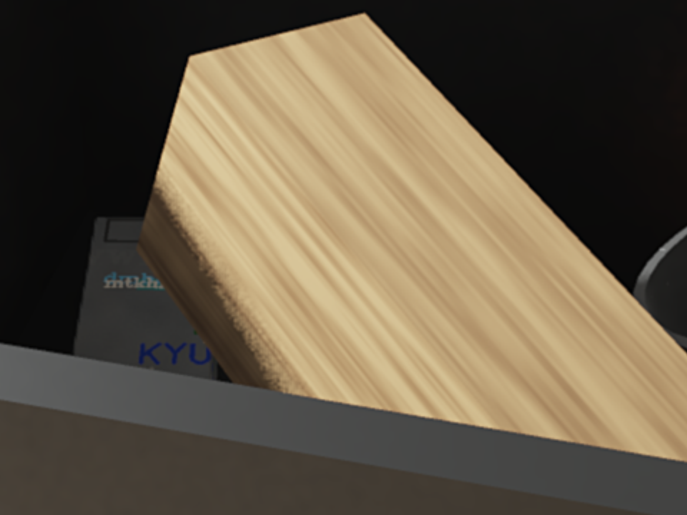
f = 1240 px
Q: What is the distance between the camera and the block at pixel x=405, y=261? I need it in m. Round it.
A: It's 0.25 meters away.
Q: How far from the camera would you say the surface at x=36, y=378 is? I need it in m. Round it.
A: 0.18 meters, roughly.
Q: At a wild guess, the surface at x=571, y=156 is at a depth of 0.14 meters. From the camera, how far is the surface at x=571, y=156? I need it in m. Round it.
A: About 0.48 meters.
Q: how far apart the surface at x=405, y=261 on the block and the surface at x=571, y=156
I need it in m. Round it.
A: About 0.24 meters apart.
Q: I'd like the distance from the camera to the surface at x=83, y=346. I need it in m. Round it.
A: It's 0.43 meters away.
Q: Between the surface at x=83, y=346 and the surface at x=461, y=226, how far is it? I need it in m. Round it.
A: ~0.2 meters
